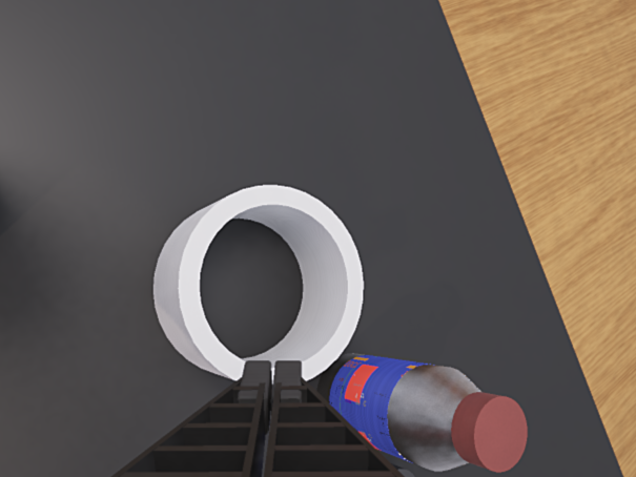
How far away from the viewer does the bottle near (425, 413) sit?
9.4 in.
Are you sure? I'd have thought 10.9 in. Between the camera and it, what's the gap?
9.4 in.
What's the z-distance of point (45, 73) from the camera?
10.2 in.
